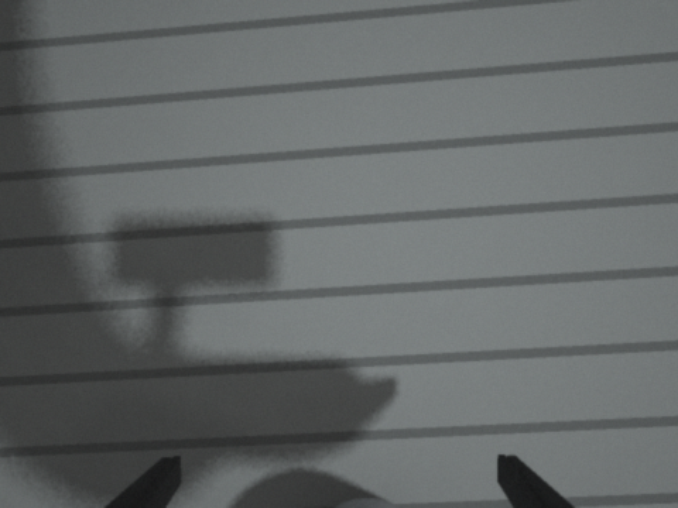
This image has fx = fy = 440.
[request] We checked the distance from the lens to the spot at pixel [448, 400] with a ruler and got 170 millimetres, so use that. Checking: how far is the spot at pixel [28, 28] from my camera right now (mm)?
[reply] 193 millimetres
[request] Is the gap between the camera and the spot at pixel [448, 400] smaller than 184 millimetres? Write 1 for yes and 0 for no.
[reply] 1
